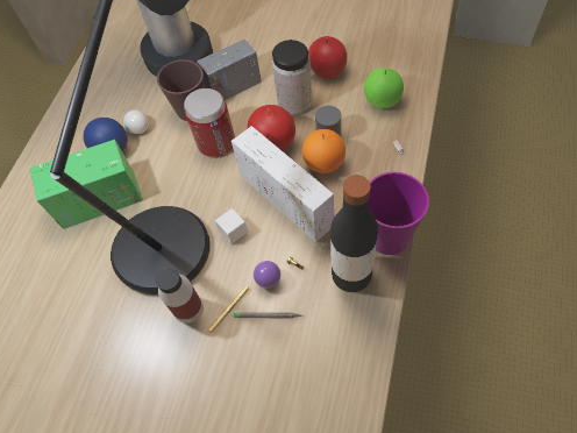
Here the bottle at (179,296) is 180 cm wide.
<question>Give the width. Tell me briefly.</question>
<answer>I think there's been a mix-up: it looks like 3.9 cm, not 180 cm.</answer>
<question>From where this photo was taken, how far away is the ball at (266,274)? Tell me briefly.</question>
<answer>Depth: 74.3 cm.</answer>
